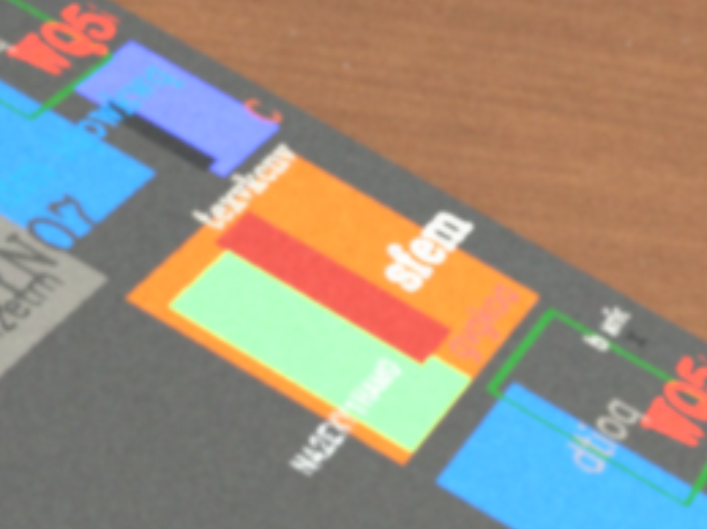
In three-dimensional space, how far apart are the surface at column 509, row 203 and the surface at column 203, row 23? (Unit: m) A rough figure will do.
0.06 m
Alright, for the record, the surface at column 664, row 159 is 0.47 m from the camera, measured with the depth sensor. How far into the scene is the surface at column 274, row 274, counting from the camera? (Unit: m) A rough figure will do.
0.35 m
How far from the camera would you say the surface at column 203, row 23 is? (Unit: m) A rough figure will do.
0.45 m
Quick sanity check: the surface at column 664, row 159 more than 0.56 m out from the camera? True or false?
false
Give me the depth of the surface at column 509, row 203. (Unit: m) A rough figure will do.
0.44 m
